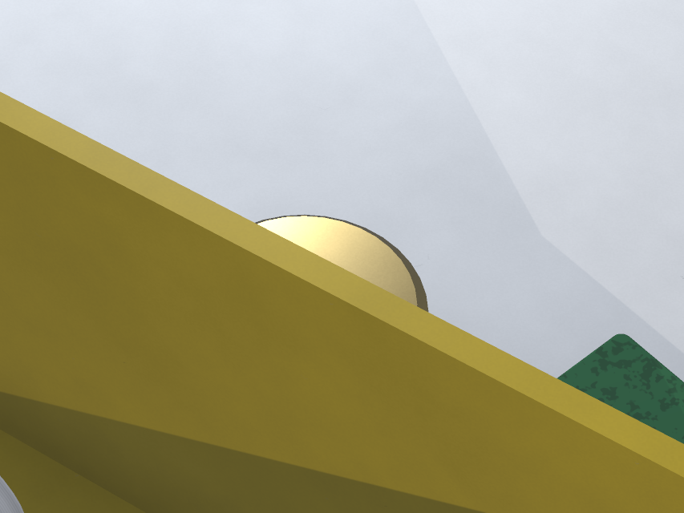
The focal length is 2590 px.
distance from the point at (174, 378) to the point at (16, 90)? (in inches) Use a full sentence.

The vector from the point at (174, 378) to the point at (16, 90) has a length of 9.1 inches.

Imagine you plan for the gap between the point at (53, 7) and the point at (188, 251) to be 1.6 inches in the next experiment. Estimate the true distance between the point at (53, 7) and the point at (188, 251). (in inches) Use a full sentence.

Measured point to point, the point at (53, 7) and the point at (188, 251) are 11.9 inches apart.

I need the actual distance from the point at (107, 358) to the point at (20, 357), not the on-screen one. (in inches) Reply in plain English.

Straight-line distance, the point at (107, 358) to the point at (20, 357): 1.8 inches.

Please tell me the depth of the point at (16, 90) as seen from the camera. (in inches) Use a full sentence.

Relative to the camera, the point at (16, 90) sits at a depth of 38.7 inches.

